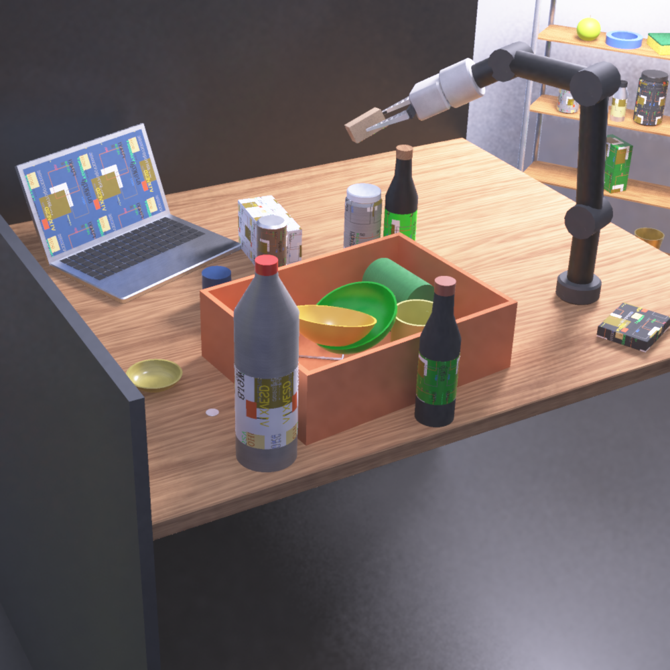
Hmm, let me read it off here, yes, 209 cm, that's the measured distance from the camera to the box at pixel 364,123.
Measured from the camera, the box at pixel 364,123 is 209 cm away.
